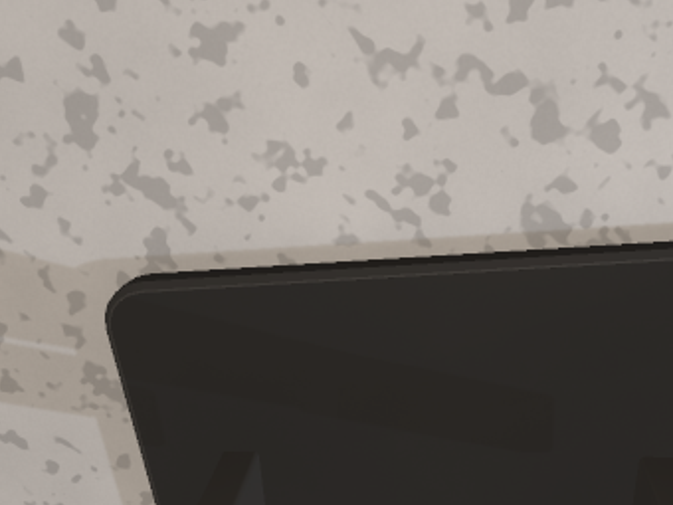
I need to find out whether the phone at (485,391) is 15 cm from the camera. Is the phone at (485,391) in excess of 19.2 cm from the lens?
Nope
